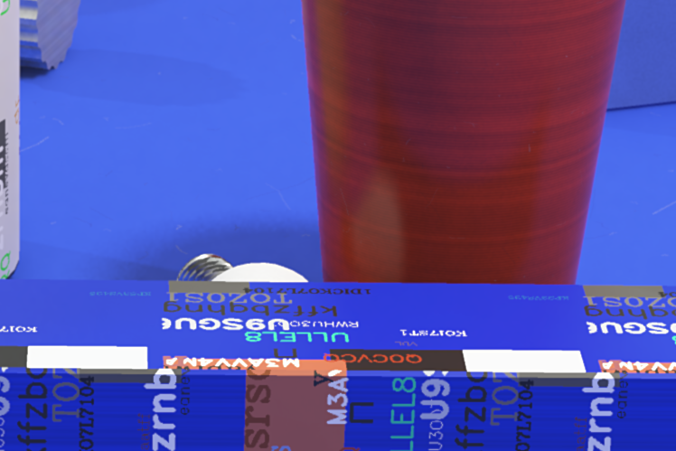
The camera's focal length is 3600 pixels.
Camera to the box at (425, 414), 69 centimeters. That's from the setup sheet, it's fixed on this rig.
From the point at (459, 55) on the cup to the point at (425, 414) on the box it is 8 centimeters.
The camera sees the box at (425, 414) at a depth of 69 centimeters.
